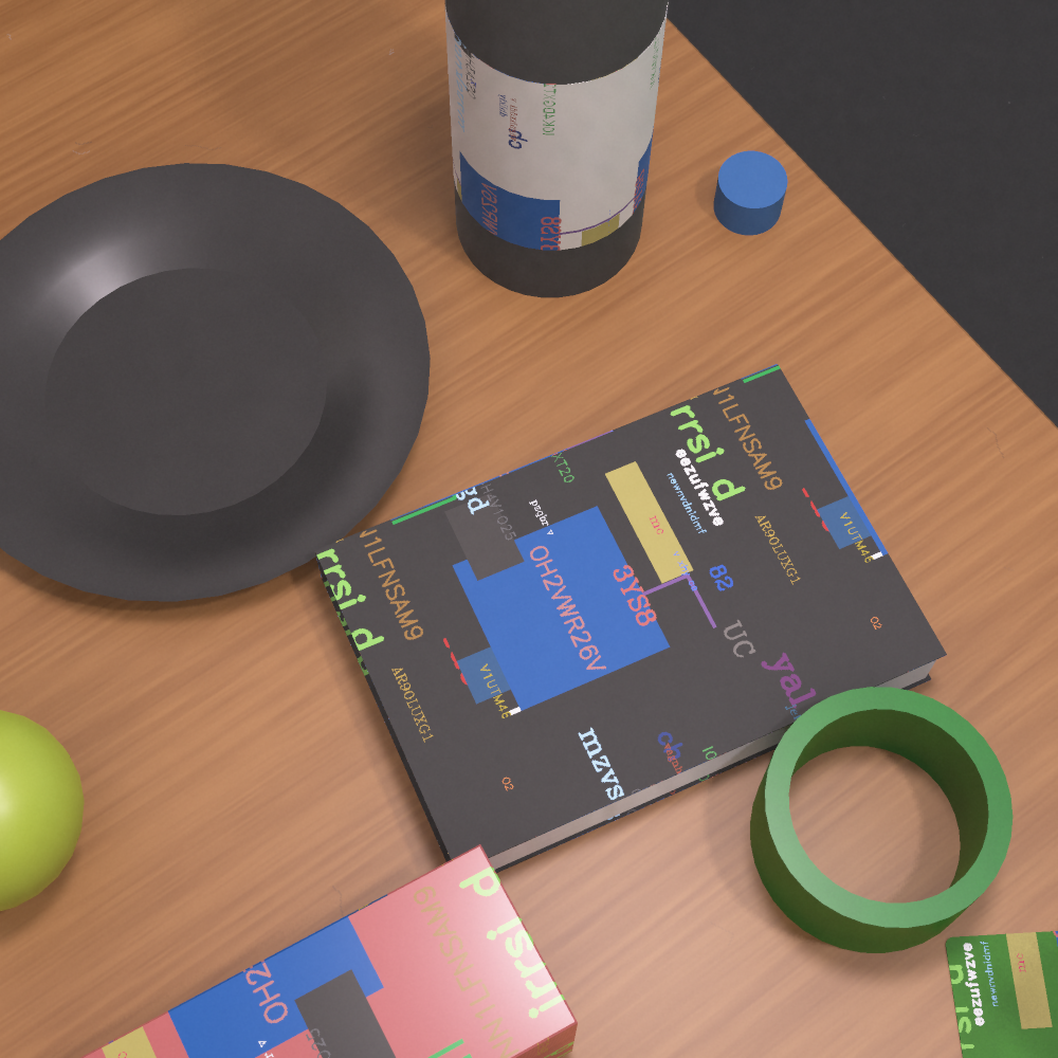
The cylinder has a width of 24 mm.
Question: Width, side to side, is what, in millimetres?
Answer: 24 mm

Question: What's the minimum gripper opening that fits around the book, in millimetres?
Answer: 116 mm

